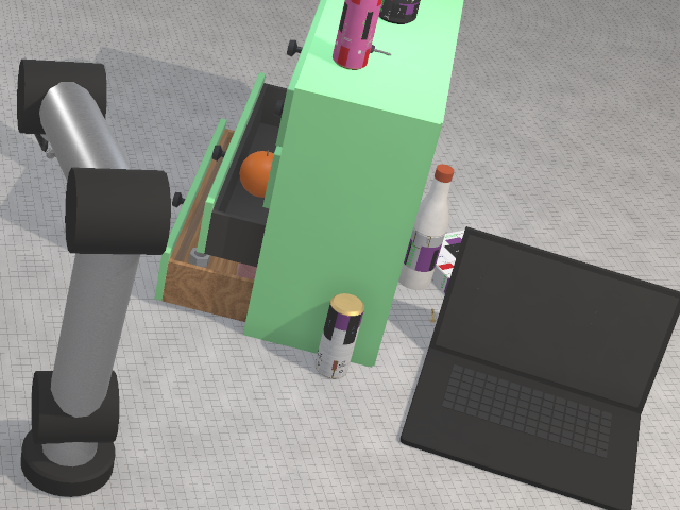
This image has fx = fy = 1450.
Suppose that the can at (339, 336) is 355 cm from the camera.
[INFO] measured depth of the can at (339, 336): 355 cm.
